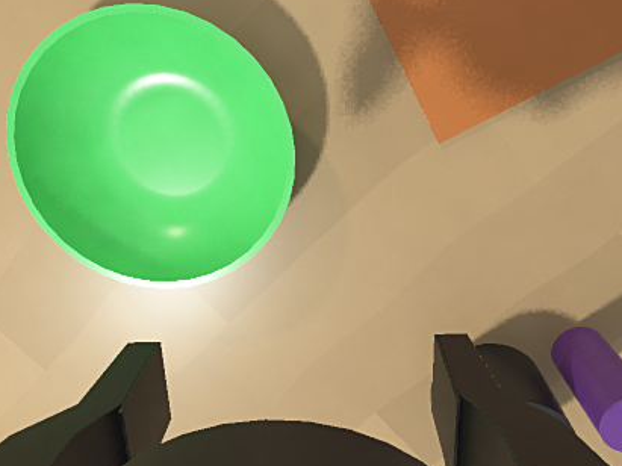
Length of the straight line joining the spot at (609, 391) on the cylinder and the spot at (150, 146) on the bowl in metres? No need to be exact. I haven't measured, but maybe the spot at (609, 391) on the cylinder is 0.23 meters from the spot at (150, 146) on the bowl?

0.22 meters

